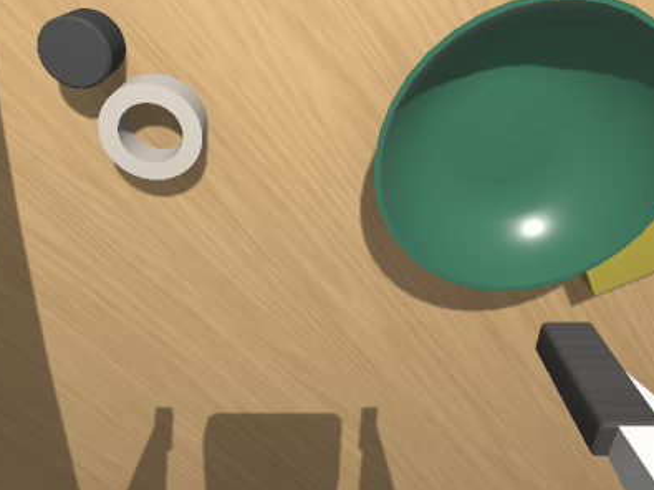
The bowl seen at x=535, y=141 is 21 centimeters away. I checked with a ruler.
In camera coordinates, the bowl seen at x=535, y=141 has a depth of 21 centimeters.
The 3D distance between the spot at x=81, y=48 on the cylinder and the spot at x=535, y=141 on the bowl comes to 17.1 centimeters.
